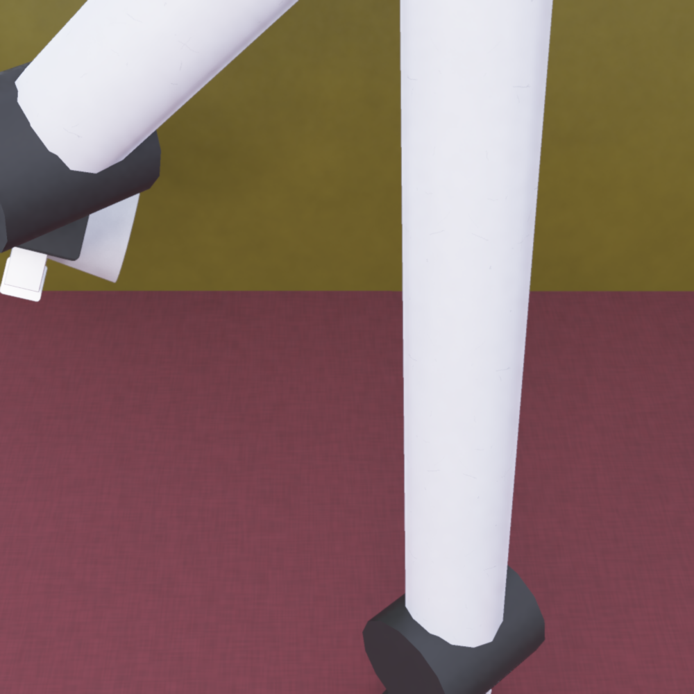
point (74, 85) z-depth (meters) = 0.376
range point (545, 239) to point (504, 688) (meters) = 0.394
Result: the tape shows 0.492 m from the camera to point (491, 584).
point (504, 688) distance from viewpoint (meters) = 0.675
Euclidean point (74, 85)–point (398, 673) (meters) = 0.319
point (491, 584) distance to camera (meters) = 0.492
